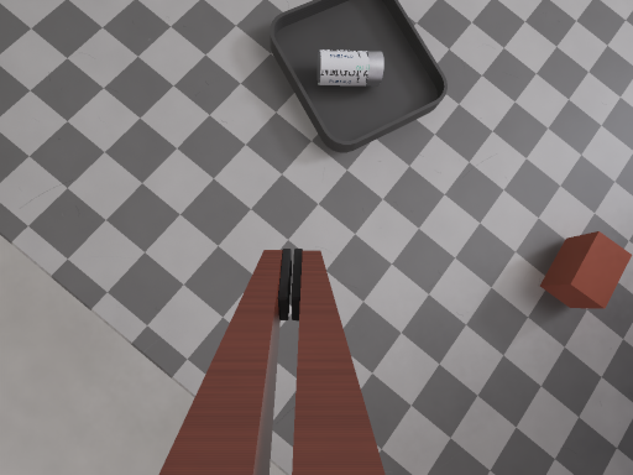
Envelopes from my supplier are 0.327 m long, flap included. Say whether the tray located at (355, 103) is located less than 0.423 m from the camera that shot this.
yes

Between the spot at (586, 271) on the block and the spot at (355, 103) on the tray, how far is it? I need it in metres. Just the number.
0.219

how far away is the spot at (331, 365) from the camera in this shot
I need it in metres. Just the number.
0.075

